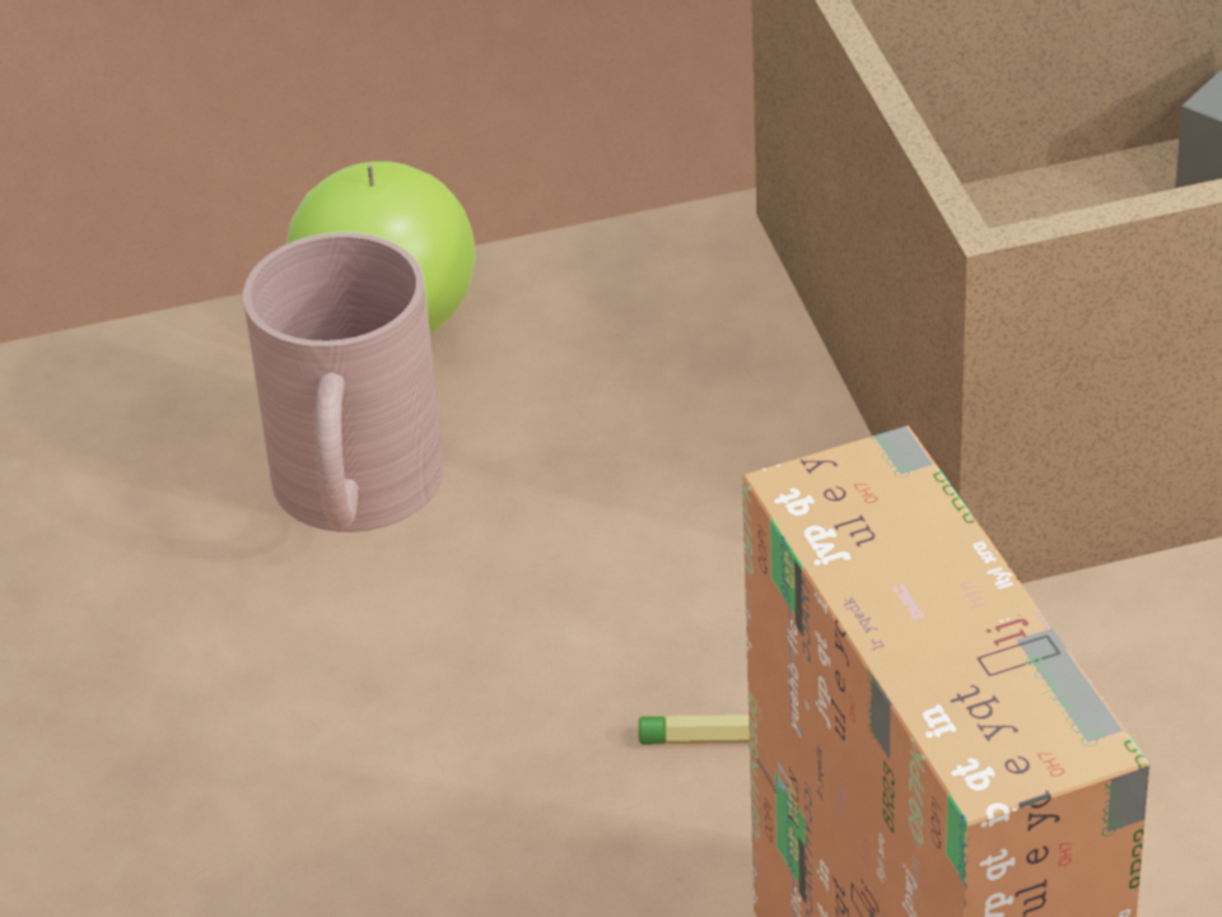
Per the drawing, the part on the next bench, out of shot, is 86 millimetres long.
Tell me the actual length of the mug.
about 120 millimetres
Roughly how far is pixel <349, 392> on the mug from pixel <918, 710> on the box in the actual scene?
about 395 millimetres
